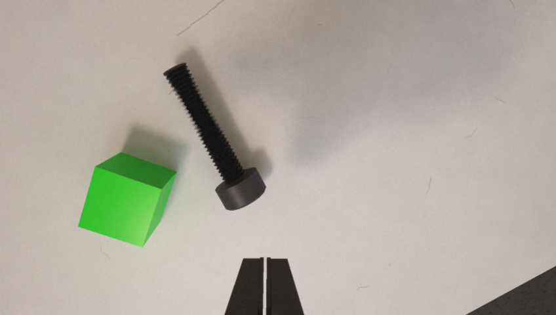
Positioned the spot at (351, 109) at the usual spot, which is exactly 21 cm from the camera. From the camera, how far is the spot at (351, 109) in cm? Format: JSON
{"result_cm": 21}

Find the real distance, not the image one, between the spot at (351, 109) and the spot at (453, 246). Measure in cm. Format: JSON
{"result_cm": 11}

